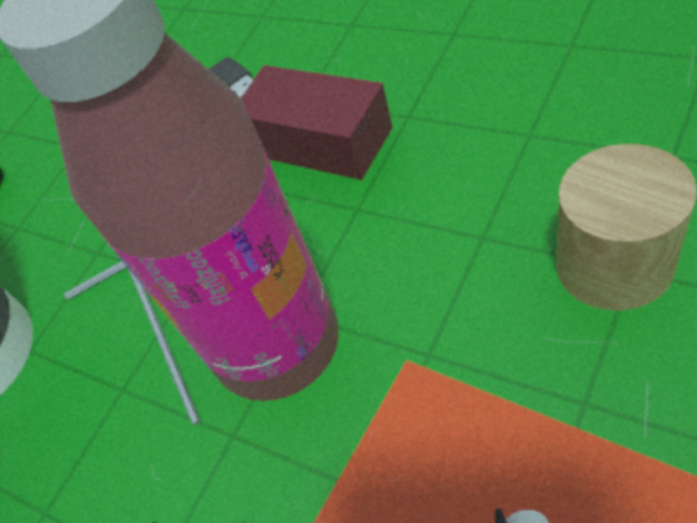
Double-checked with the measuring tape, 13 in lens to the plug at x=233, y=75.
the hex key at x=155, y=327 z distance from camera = 10.3 in
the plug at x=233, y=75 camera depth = 13 in
